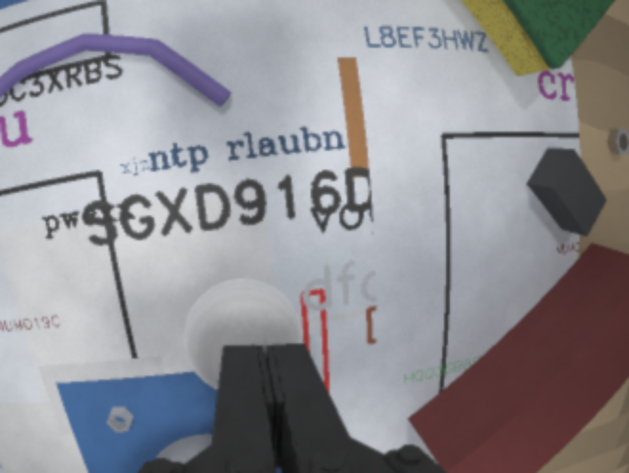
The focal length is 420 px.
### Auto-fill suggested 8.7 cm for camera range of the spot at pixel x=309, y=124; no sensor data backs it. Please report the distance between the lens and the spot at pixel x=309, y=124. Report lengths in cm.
15.1 cm

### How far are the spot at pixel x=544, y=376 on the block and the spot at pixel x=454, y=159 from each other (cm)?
9.6 cm

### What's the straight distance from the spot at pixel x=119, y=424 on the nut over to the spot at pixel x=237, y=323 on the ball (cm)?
8.6 cm

